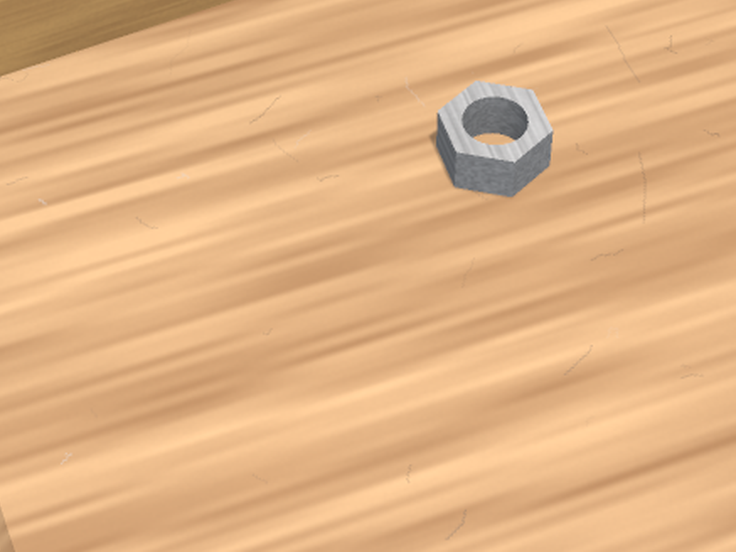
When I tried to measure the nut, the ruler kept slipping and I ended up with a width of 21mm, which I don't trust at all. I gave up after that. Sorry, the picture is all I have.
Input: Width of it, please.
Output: Roughly 18mm
